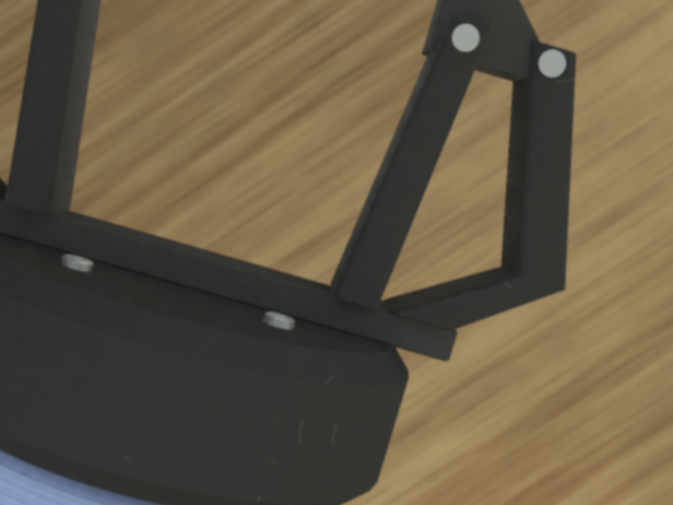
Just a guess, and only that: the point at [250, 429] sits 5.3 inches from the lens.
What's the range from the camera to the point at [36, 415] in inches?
6.7 inches
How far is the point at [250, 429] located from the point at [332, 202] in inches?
13.3 inches
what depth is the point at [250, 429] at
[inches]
6.8 inches
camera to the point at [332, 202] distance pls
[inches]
20 inches
